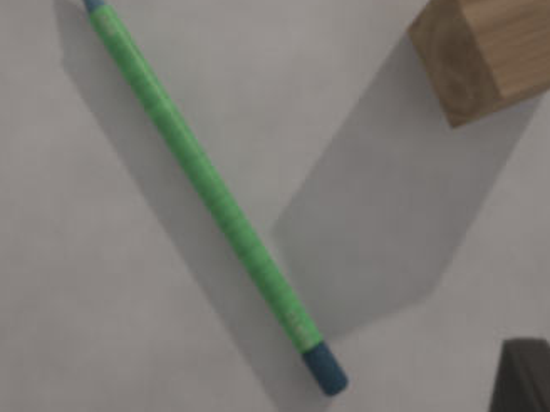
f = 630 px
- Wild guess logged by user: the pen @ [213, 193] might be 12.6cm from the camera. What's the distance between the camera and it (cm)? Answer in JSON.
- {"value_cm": 17}
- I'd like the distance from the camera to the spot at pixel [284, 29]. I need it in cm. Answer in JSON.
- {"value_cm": 18.6}
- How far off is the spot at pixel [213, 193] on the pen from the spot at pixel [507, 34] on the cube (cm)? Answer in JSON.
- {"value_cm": 8.7}
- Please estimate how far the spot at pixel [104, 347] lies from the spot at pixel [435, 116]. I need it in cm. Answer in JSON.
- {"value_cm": 11.5}
